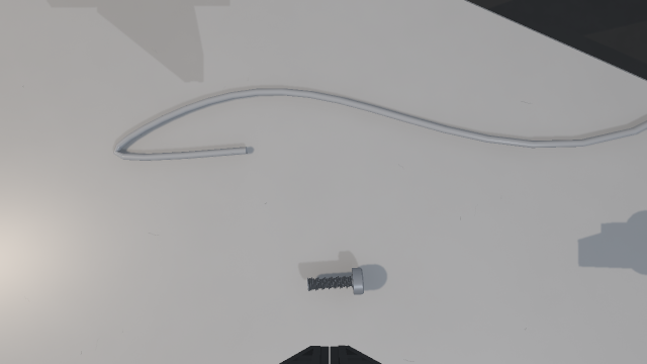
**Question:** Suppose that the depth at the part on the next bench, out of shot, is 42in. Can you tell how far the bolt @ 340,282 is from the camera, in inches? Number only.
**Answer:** 9.1

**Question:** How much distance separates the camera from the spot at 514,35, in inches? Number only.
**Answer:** 9.8

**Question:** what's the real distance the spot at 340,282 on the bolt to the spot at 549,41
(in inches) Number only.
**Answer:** 7.7

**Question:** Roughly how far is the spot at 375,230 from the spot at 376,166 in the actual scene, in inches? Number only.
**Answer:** 1.5

